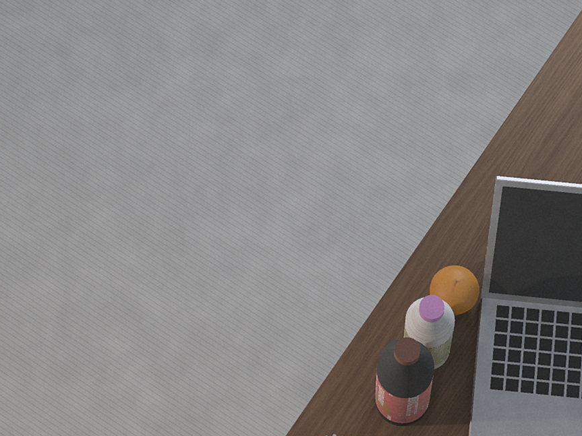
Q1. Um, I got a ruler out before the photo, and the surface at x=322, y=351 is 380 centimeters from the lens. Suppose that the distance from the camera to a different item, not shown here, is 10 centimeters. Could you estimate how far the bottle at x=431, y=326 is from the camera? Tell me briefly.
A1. 282 centimeters.

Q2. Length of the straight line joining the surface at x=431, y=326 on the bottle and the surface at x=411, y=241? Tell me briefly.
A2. 106 centimeters

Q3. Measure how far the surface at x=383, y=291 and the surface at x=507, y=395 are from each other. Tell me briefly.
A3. I get 92 centimeters.

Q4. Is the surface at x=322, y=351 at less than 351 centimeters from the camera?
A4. no

